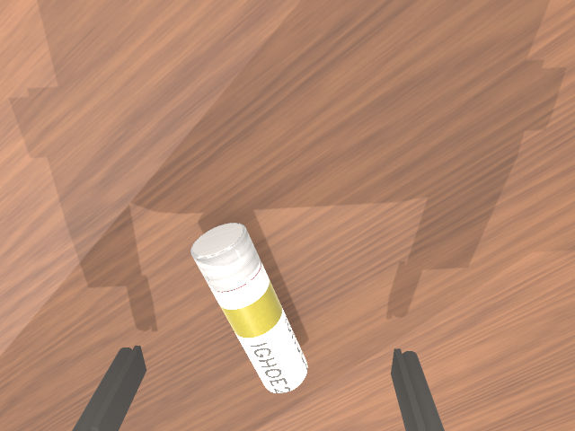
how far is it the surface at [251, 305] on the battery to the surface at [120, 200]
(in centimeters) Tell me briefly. About 4.1 centimetres.
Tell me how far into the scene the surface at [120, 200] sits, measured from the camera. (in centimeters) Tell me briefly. Approximately 9.1 centimetres.
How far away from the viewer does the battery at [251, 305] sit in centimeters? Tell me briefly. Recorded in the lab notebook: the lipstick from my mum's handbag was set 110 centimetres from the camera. About 9 centimetres from the camera.
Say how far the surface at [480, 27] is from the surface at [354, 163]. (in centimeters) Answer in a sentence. My estimate is 3.7 centimetres.
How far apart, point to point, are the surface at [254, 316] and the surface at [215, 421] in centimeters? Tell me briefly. Close to 6.7 centimetres.
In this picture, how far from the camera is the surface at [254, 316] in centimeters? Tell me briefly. Depth: 9.2 centimetres.
